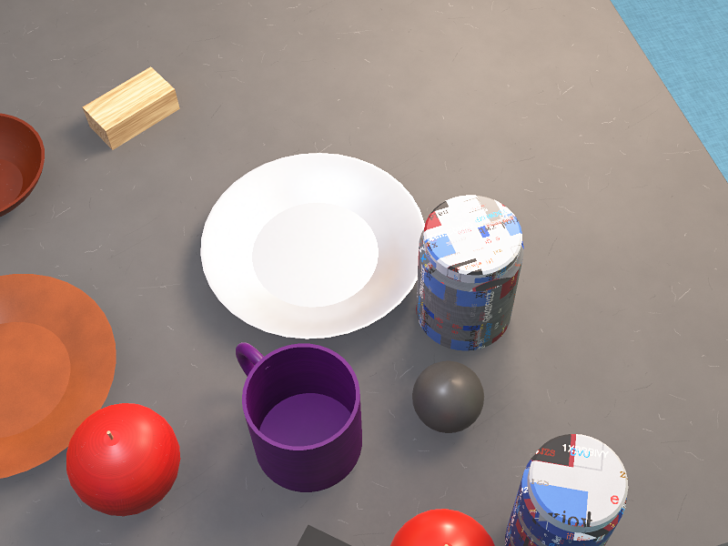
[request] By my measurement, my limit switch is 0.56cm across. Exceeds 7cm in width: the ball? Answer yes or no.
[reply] No.
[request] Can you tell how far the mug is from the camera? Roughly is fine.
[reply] 80cm.
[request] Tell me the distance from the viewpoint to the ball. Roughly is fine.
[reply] 75cm.
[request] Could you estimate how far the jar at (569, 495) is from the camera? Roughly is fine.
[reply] 62cm.
